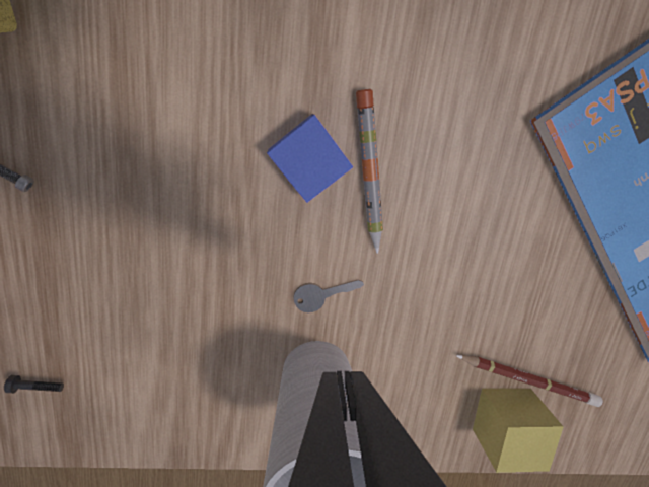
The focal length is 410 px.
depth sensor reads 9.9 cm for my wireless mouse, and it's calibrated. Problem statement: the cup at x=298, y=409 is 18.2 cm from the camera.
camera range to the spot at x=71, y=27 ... 17.6 cm
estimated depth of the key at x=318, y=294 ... 22.5 cm
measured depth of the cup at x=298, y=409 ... 18.2 cm
